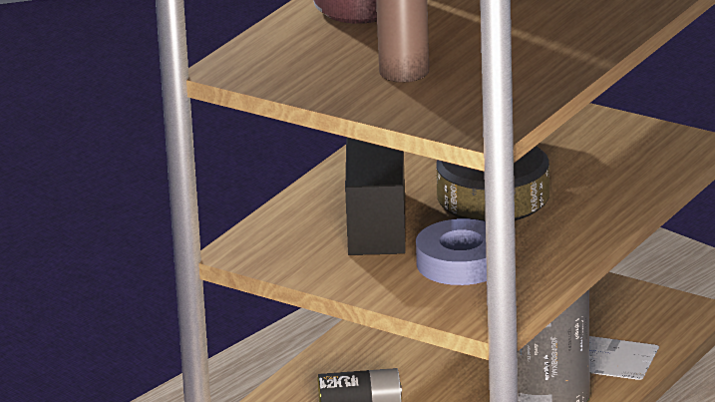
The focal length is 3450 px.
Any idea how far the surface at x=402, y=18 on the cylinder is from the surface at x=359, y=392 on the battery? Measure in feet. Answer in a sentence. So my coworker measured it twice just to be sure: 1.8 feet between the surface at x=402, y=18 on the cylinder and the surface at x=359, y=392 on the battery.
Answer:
Going straight from the surface at x=402, y=18 on the cylinder to the surface at x=359, y=392 on the battery covers 1.8 feet.
